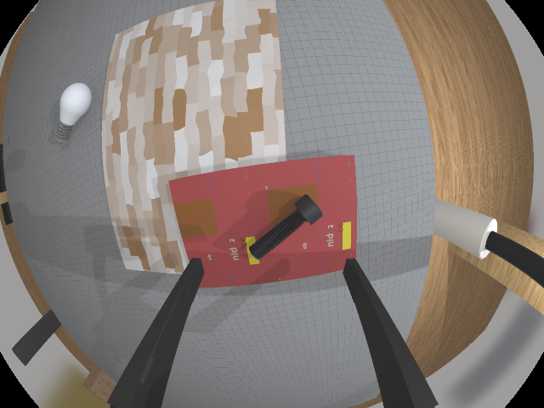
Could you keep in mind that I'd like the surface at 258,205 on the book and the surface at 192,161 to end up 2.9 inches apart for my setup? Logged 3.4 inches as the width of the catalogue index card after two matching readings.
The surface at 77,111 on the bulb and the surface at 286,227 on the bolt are 11.2 inches apart.
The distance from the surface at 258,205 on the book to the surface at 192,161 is 3.1 inches.
